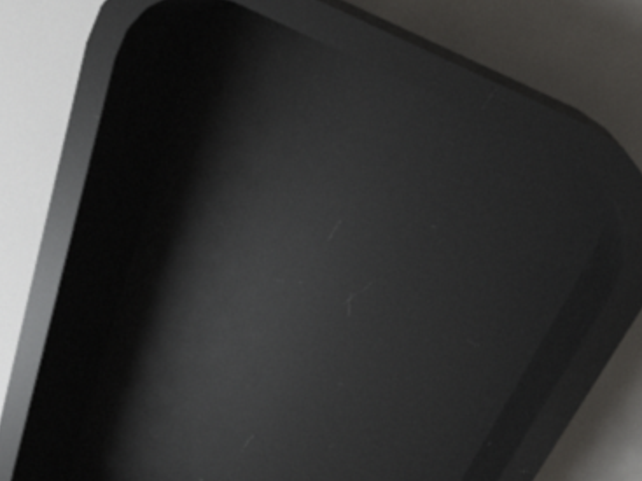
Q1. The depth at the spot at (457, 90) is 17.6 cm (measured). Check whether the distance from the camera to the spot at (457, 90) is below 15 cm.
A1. no

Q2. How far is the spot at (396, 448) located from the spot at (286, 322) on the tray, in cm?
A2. about 6.3 cm

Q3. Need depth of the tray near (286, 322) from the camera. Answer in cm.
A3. about 25.8 cm

